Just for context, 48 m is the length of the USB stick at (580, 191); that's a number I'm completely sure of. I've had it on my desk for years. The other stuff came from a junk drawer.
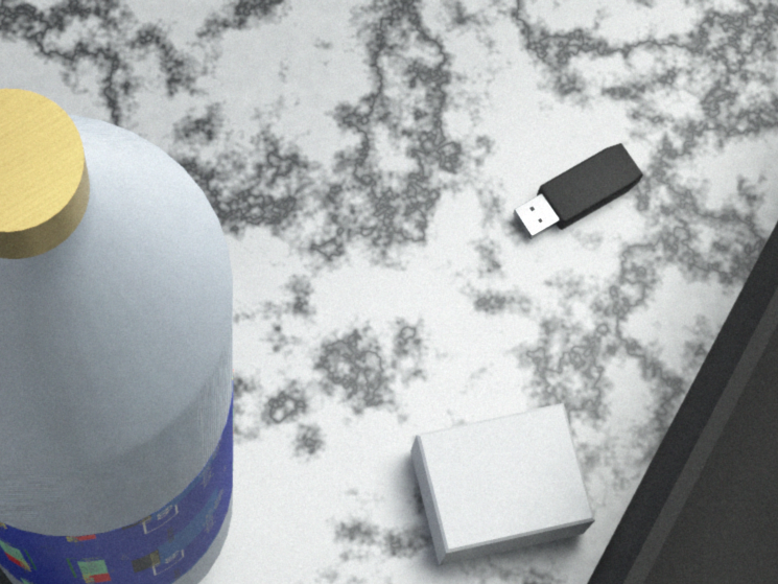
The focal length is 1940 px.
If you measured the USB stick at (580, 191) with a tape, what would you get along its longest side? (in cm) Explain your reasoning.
48 m can't be right, so I'll go by the picture.
Distance from the camera ≈ 70.2 cm
Opposite edges: (520, 225), (633, 160)
Size in pixels = √((633 − 520)² + (225 − 160)²) = 130 px
Physical size = distance from the camera × size in pixels ÷ focal length = 70.2 × 130 ÷ 1940 = 4.7 cm
